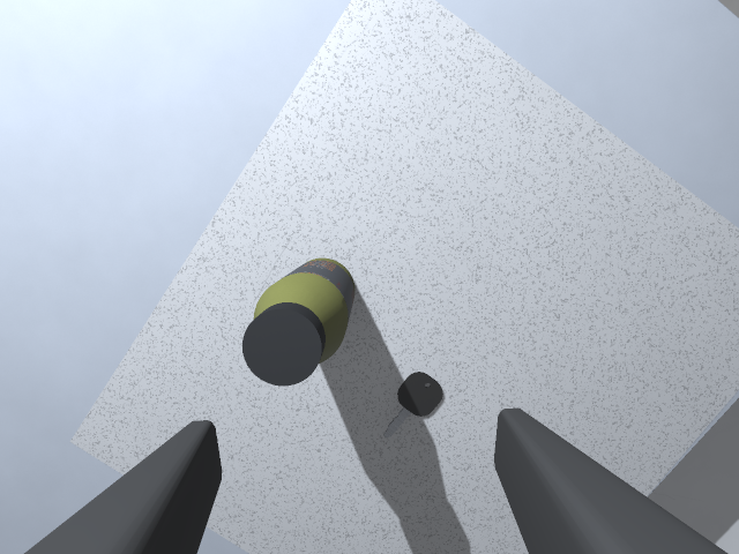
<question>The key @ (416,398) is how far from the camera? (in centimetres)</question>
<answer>30.1 centimeters</answer>
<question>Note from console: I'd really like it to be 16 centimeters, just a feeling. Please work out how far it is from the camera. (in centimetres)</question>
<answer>30.1 centimeters</answer>
